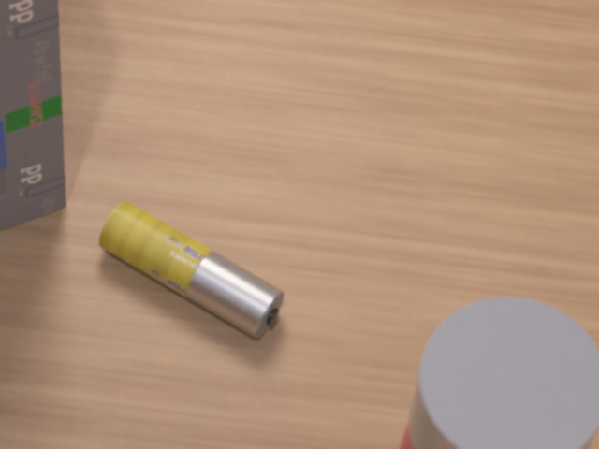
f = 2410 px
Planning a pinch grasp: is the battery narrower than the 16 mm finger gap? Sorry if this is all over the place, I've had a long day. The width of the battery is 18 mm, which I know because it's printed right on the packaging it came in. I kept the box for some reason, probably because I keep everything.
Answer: No.
